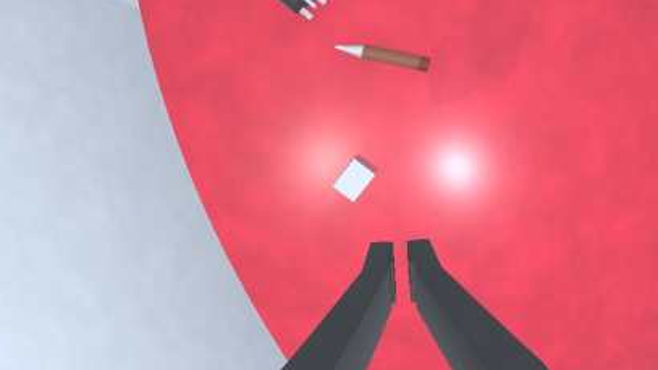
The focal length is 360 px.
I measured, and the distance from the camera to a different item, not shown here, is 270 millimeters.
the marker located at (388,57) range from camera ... 358 millimeters
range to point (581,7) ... 317 millimeters
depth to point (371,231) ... 428 millimeters
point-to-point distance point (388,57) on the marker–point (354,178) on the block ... 137 millimeters
